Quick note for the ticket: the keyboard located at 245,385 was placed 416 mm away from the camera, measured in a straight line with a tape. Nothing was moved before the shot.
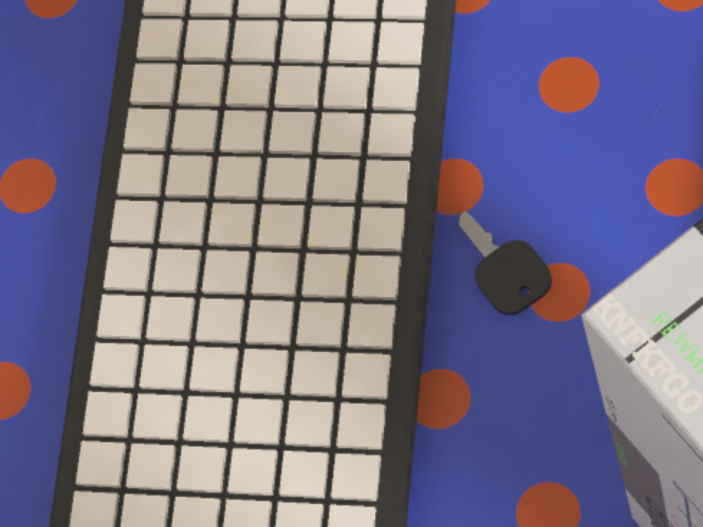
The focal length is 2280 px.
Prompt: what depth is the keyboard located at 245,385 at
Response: 416 mm

